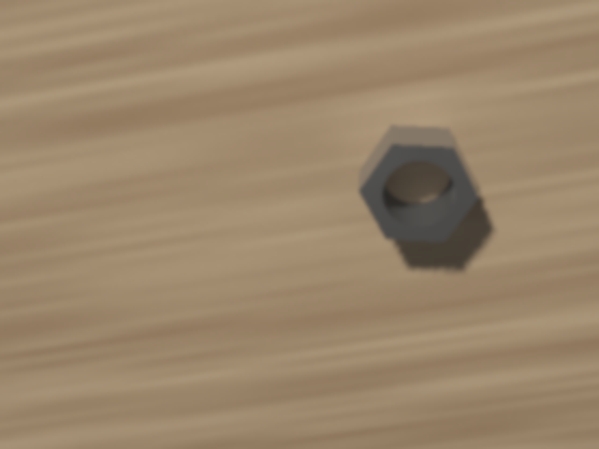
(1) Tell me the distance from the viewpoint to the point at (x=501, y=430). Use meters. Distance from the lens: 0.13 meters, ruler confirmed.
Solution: 0.13 meters
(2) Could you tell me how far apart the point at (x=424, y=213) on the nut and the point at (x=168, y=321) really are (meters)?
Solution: Roughly 0.04 meters
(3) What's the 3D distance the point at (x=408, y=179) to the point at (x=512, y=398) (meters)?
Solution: Roughly 0.04 meters
